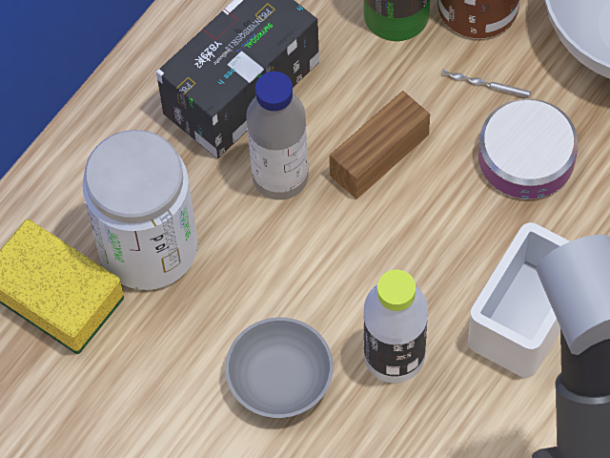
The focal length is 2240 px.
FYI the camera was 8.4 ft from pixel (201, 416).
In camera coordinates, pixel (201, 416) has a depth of 8.4 ft.
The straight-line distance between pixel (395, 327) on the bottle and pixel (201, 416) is 0.9 ft.
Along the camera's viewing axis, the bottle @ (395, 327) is 8 ft out.
